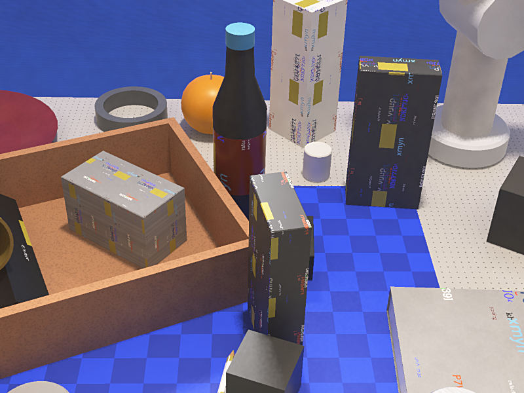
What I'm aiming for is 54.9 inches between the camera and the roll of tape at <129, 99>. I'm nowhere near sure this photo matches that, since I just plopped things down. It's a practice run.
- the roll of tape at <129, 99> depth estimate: 44 inches
